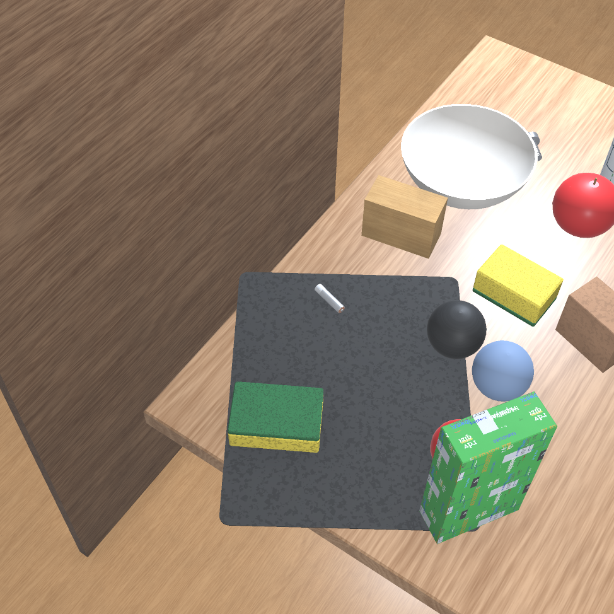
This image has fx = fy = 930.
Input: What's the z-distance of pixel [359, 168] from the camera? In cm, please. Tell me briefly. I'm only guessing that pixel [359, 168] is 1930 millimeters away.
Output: The distance between the lens and pixel [359, 168] is 234.6 centimeters.
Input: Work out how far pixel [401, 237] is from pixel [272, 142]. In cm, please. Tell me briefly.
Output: Going straight from pixel [401, 237] to pixel [272, 142] covers 50 centimeters.
